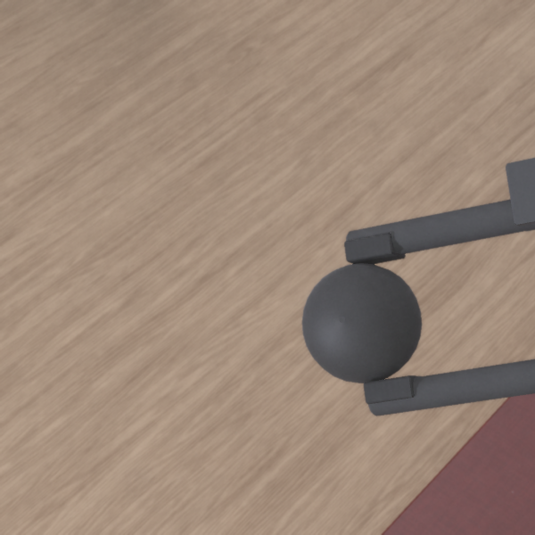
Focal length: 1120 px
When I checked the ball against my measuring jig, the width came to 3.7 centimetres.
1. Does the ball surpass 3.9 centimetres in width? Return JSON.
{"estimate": false}
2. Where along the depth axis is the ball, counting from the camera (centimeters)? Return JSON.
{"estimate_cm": 33.9}
